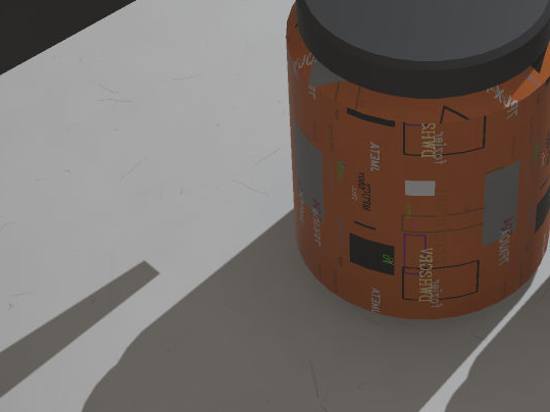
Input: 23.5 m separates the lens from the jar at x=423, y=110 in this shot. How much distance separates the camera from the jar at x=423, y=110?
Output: I think there's been a mix-up: it looks like 23.5 in, not 23.5 m.
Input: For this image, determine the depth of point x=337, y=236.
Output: approx. 25.5 in
